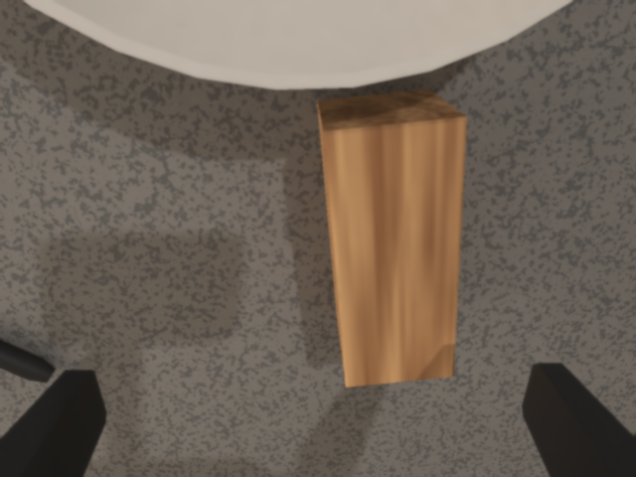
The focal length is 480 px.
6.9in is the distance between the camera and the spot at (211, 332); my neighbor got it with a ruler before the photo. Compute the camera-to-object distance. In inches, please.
6.9

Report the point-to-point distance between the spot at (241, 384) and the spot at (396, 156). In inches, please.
4.7

